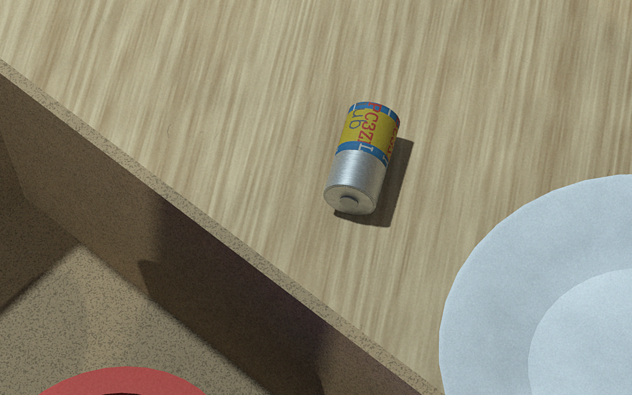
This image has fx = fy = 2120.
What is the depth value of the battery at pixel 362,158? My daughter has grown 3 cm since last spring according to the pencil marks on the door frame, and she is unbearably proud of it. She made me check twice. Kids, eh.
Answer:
100.9 cm
